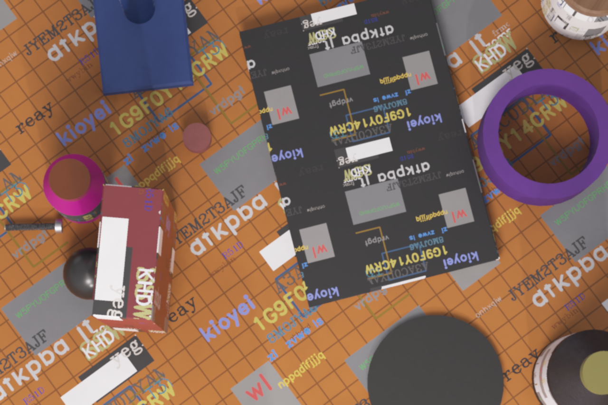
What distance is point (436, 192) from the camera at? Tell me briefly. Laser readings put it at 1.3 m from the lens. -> Depth: 1.3 m.
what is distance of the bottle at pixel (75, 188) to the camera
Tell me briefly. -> 1.23 m from the camera.
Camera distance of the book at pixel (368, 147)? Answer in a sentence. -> It's 1.3 m away.
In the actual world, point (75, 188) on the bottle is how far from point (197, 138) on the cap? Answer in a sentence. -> It comes to 0.1 m.
